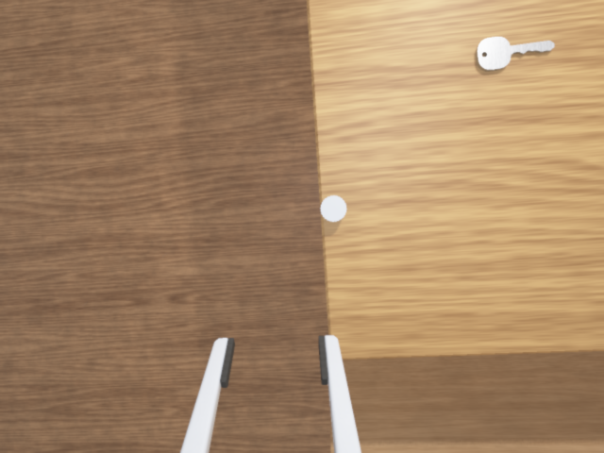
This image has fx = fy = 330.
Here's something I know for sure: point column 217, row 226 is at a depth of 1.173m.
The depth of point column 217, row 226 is 1.173m.
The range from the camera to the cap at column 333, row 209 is 0.251m.
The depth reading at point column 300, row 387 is 1.172m.
